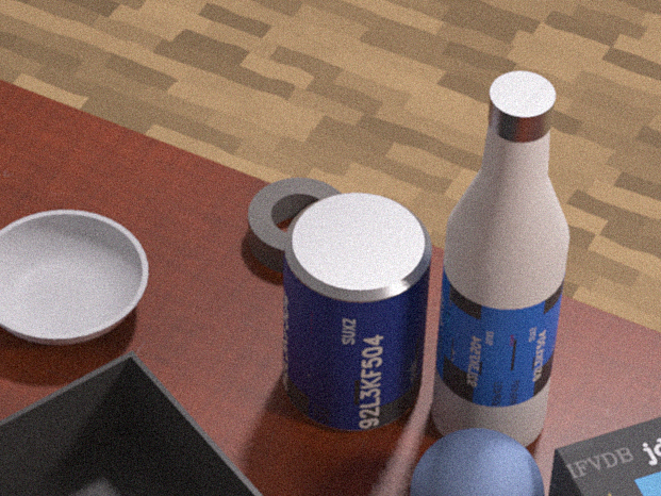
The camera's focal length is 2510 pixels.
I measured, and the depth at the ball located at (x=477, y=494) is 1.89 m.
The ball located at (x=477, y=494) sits 1.89 m from the camera.
